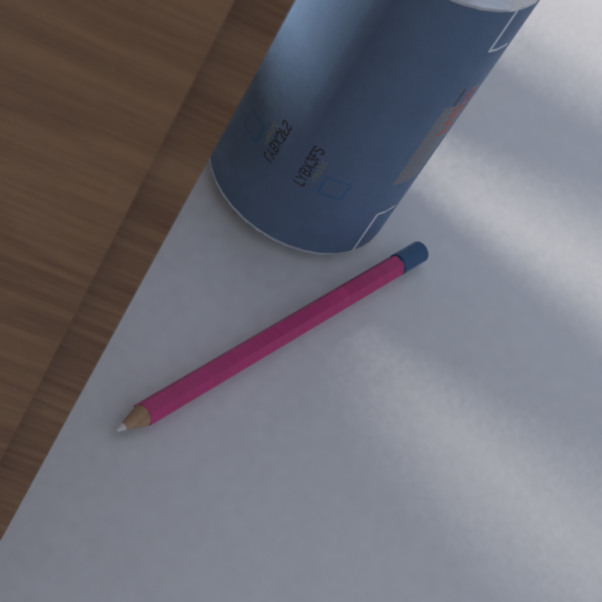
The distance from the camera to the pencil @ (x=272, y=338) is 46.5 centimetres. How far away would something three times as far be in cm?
139.5 centimetres.
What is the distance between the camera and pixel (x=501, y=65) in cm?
About 61 centimetres.
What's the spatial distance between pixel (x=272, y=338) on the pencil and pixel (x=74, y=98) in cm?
About 23.1 centimetres.
